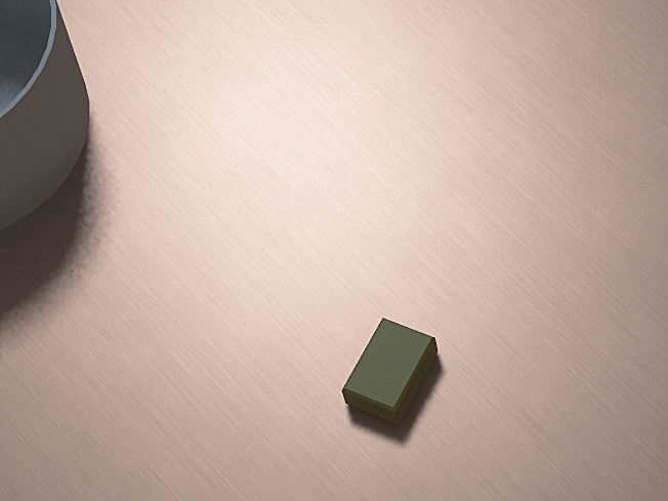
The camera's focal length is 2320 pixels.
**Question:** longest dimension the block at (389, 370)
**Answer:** 0.05 m

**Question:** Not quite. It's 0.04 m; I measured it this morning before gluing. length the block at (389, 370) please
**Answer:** 0.04 m

